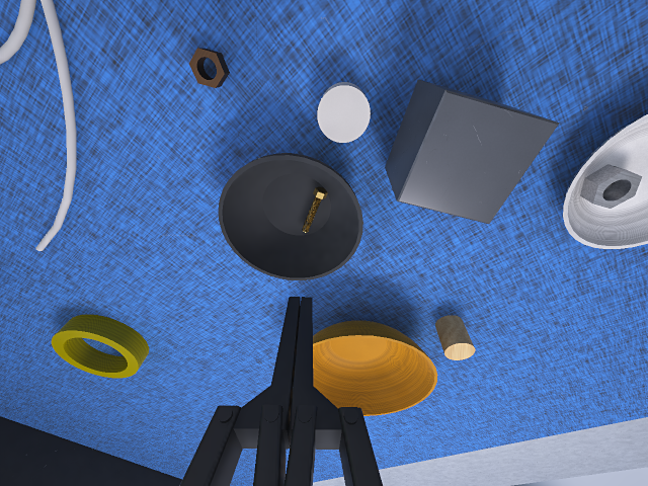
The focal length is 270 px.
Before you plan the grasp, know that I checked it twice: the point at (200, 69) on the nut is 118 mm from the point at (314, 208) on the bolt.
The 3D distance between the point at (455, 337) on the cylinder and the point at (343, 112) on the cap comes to 240 mm.
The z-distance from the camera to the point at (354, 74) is 177 mm.
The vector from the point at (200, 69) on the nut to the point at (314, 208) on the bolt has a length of 118 mm.
